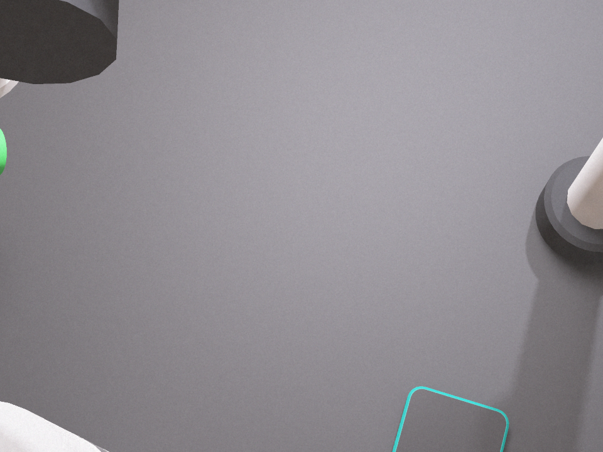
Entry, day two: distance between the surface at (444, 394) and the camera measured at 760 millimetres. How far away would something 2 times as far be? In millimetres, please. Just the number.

1520

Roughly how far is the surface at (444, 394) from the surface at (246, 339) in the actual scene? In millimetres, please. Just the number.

173

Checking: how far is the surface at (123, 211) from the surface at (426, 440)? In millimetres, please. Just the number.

332

